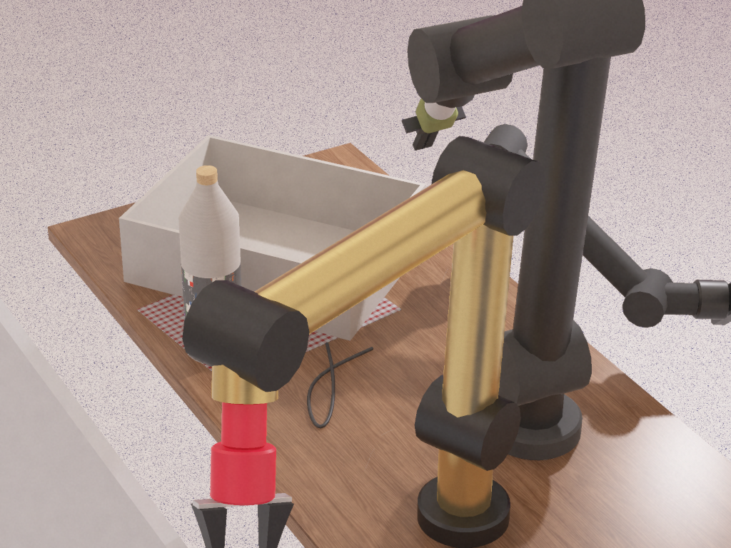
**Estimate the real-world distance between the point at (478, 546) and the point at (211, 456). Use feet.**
Around 1.8 feet.

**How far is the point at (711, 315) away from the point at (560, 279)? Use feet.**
Around 1.3 feet.

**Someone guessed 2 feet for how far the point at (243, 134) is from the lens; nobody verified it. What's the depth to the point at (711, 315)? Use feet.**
Around 8.9 feet.

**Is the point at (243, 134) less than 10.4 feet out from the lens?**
No.

